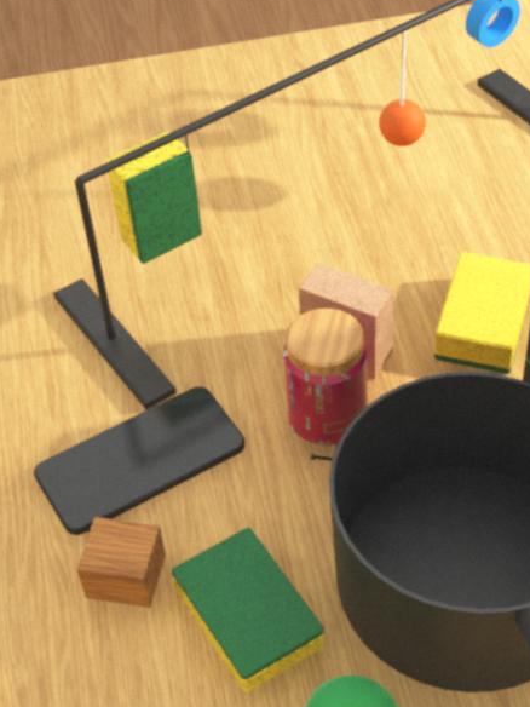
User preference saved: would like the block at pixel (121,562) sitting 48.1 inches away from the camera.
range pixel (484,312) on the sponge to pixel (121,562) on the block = 14.8 inches
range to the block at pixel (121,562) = 38.6 inches
